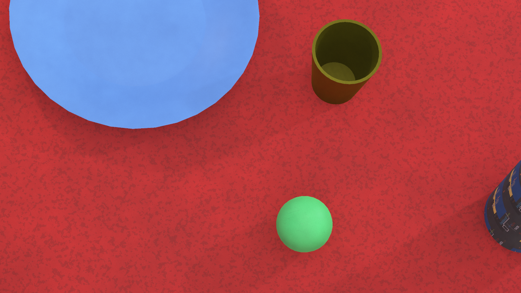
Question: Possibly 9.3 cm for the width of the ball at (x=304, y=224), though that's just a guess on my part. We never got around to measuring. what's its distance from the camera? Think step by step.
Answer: Actual size ≈ 5.2 cm
Opposite edges: (277, 230), (331, 217)
Apparent size = √((331 − 277)² + (230 − 217)²) = 56 px
Focal length ≈ 1290 px
Distance from the camera = focal length × actual size ÷ apparent size = 1290 × 5.2 ÷ 56 = 119.8 cm
